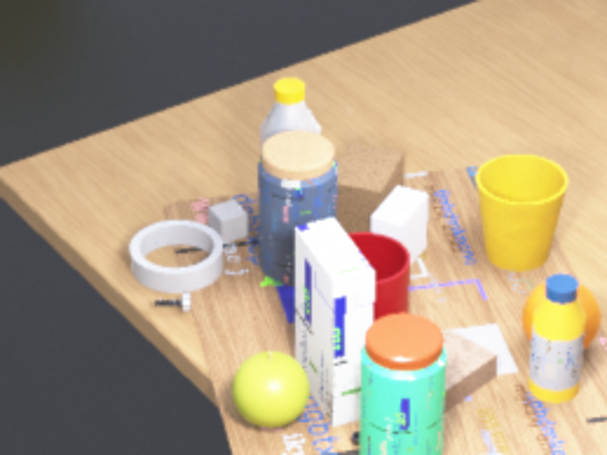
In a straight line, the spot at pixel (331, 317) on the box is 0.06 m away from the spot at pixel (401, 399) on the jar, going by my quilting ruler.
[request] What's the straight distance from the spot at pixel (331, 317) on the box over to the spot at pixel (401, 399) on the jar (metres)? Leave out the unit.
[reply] 0.06
